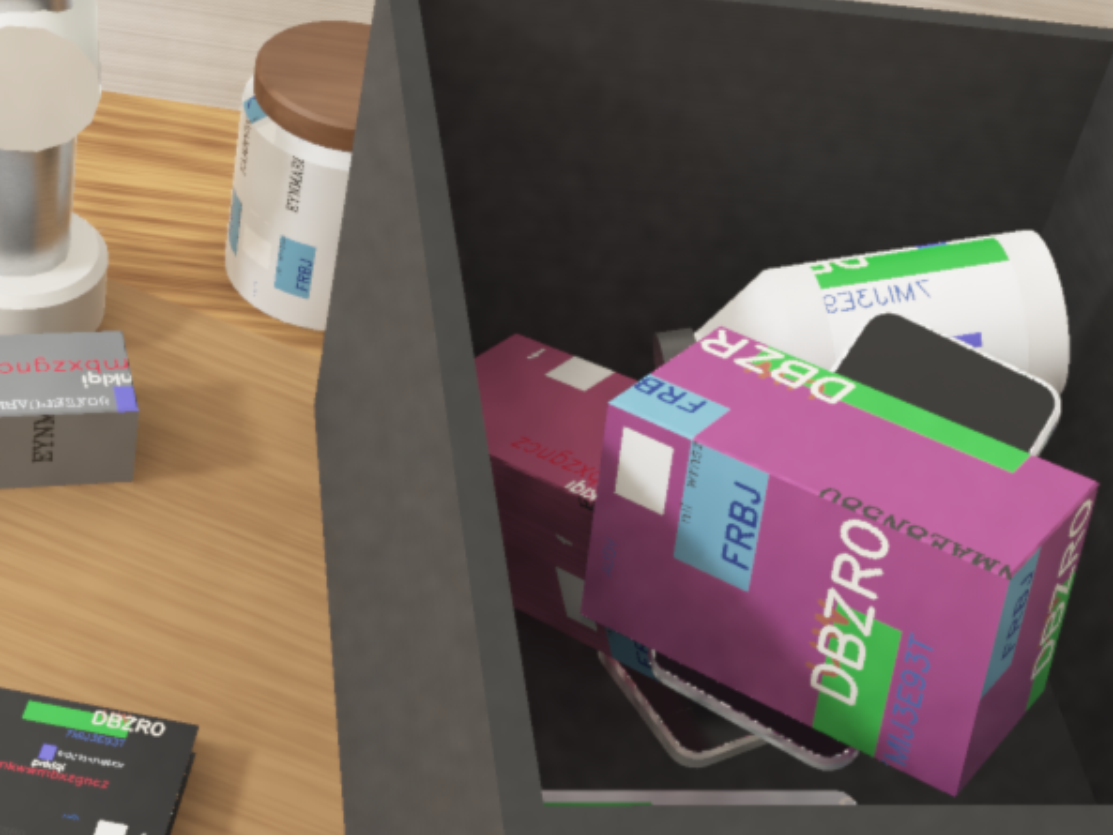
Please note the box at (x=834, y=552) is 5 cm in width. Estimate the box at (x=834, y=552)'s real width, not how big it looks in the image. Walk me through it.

Actual size ≈ 5.0 cm (given)
Answer: 5.0 cm
